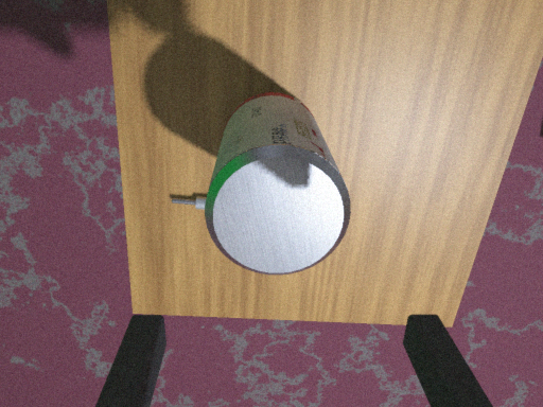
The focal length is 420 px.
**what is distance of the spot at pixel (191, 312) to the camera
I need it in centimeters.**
36.1 centimetres

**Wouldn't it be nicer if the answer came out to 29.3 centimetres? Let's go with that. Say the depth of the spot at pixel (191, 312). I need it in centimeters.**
36.1 centimetres

